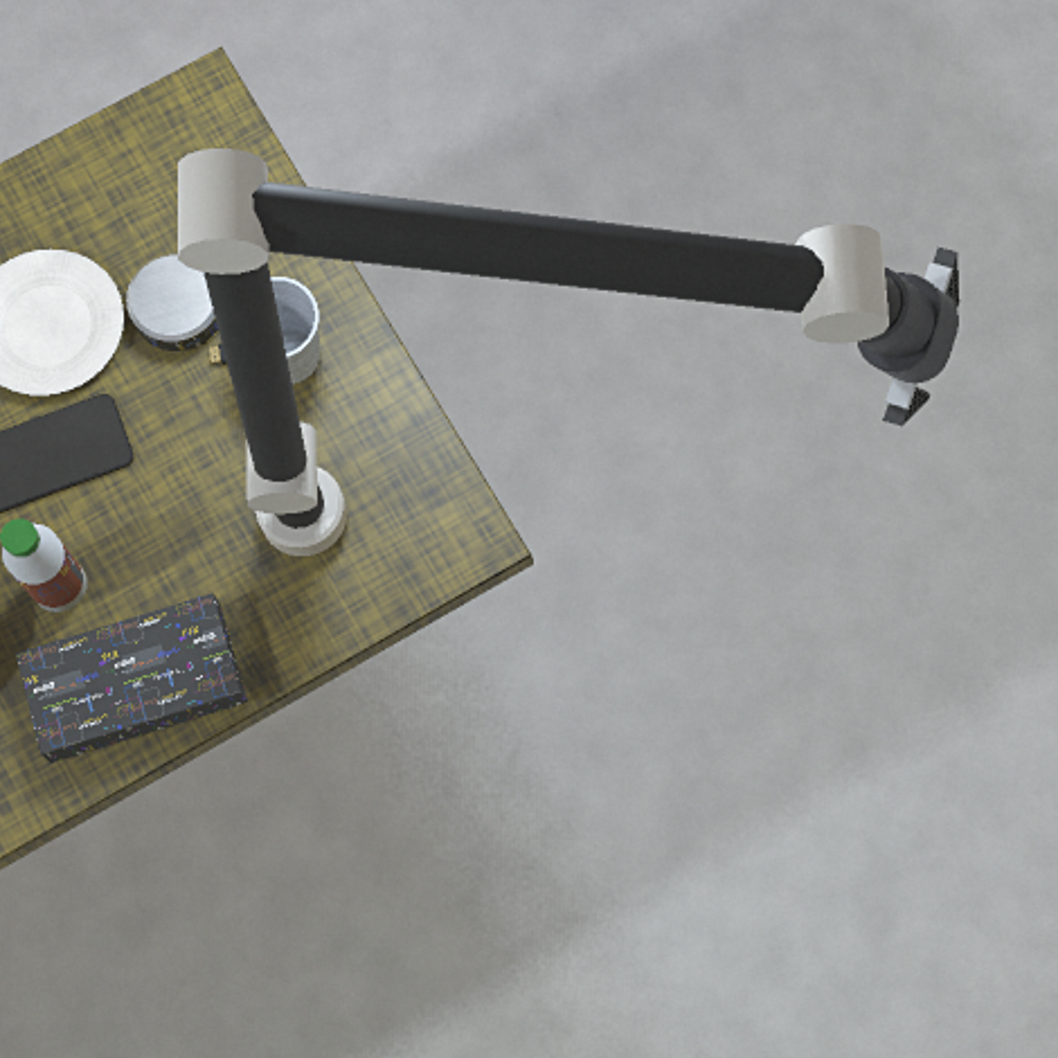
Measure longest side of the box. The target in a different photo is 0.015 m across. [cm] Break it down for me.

Depth ≈ 230.2 cm
Edges: (30, 709), (230, 647)
Size in pixels = √((230 - 30)² + (709 - 647)²) = 209 px
Focal length ≈ 2690 px
Real size = depth × size in pixels / focal length = 230.2 × 209 / 2690 = 17.9 cm
